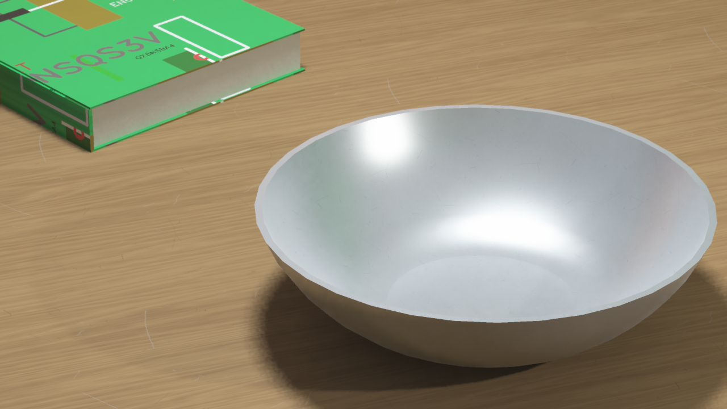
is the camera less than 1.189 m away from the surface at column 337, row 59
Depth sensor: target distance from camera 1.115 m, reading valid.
Yes

